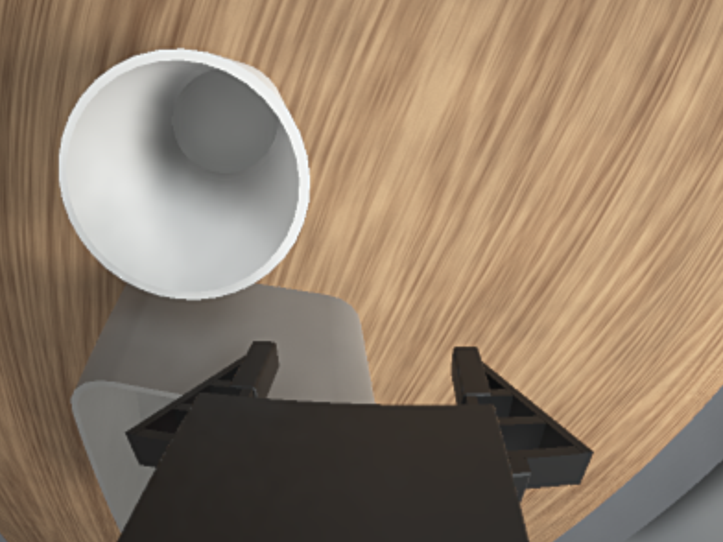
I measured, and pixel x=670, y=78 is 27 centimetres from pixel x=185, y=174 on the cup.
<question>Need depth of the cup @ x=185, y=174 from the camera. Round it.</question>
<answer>approximately 19 centimetres</answer>
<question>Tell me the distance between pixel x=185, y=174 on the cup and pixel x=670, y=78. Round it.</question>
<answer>27 centimetres</answer>
